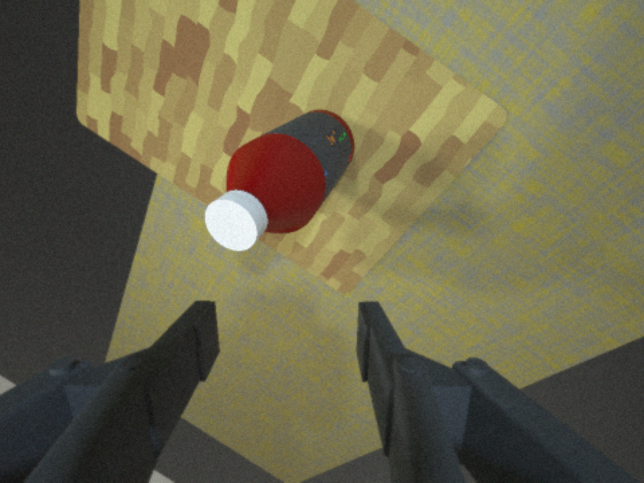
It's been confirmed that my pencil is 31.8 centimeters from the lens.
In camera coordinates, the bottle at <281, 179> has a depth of 17.8 centimeters.
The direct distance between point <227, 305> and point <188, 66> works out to 31.5 centimeters.
